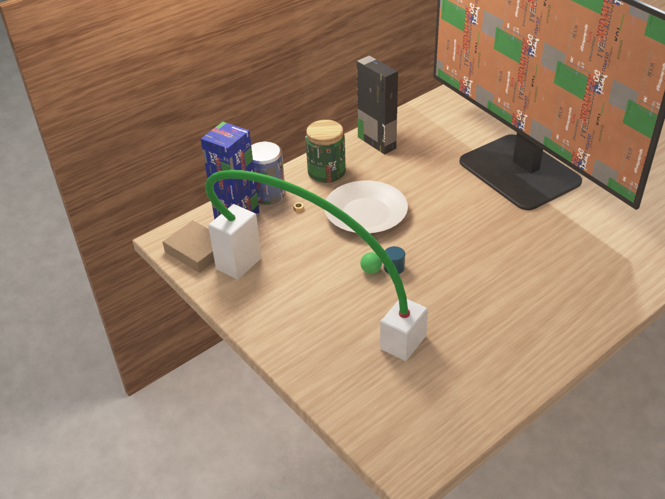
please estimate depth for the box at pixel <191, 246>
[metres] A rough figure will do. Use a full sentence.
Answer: Along the camera's viewing axis, the box at pixel <191, 246> is 1.5 m out.
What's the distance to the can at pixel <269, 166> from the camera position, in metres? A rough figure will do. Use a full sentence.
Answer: The can at pixel <269, 166> has a depth from the camera of 1.6 m.
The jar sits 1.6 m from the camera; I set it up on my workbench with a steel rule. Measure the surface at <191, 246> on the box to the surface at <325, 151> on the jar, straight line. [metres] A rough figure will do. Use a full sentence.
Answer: Between the surface at <191, 246> on the box and the surface at <325, 151> on the jar, the distance is 0.3 m.
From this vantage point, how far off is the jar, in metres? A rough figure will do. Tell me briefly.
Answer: The jar is at a depth of 1.6 m.
